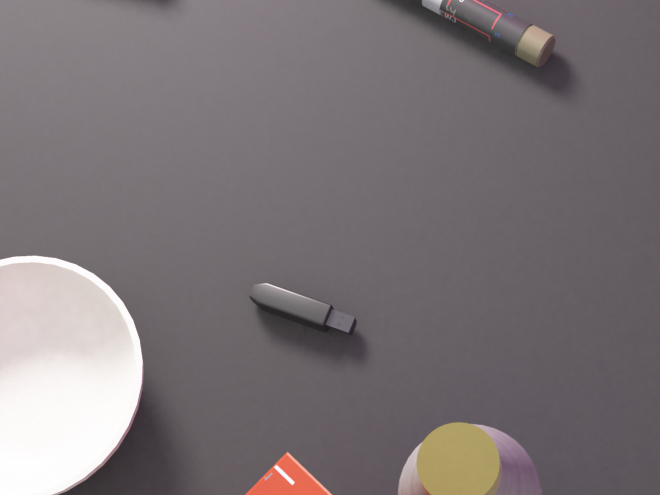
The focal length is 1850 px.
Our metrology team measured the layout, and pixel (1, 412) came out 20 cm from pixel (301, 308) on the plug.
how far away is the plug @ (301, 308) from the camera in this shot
114.2 cm

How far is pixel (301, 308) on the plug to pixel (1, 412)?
20 cm

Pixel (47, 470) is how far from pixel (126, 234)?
16.3 cm

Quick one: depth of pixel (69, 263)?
114.1 cm

